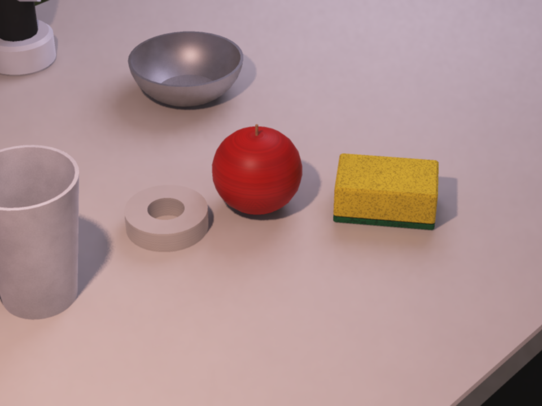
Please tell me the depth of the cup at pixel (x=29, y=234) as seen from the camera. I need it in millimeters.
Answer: 798 millimeters
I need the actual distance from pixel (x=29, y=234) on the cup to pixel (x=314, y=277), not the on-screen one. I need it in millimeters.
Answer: 237 millimeters
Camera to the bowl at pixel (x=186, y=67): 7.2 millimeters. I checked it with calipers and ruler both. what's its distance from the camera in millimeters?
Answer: 7.2 millimeters can't be right. It looks like about 1164 millimeters.
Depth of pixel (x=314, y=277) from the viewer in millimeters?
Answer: 901 millimeters
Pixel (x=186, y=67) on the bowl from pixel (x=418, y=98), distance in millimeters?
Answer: 244 millimeters
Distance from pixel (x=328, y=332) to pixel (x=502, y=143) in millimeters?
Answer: 318 millimeters
